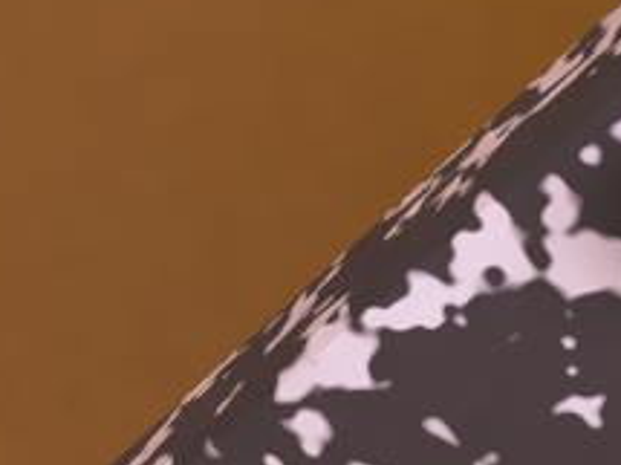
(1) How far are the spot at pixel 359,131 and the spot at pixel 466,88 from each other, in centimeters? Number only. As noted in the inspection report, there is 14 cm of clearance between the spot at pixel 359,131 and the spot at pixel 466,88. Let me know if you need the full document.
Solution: 14
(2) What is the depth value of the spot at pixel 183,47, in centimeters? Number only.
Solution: 137.3
